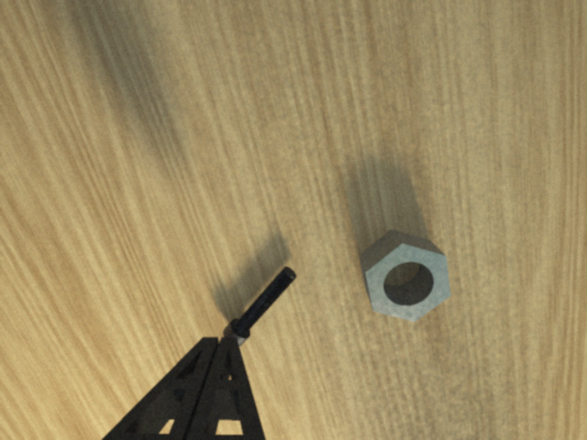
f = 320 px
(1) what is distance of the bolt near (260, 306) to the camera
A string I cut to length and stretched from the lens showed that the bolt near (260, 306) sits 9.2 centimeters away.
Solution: Depth: 9.2 centimeters.
